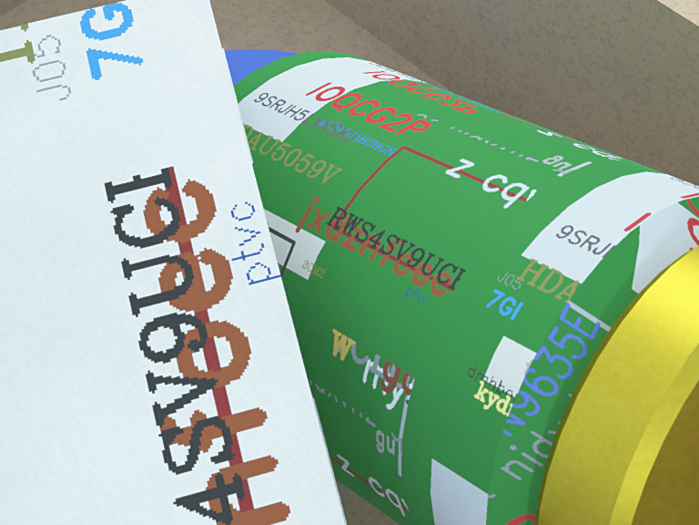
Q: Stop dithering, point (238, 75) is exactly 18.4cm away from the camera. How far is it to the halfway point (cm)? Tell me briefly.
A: Going by the figure you gave, it's 9.2cm.
